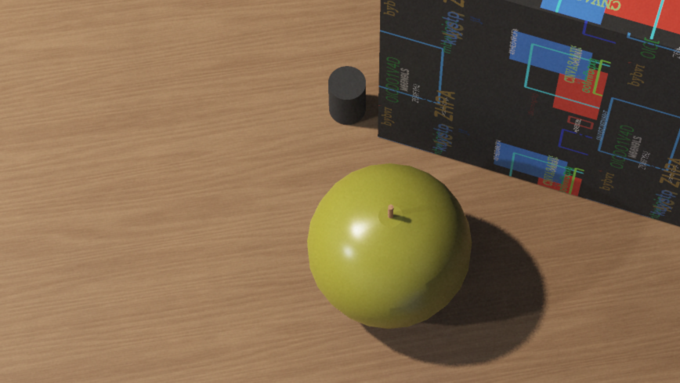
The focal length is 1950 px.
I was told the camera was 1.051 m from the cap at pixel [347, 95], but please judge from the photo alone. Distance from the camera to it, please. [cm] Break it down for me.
Actual span ~ 1.8 cm
Opposite edges: (328, 95), (365, 95)
Apparent span = 365 - 328 = 37 px
Distance from the camera = focal length * actual span / apparent span = 1950 * 1.8 / 37 = 94.9 cm
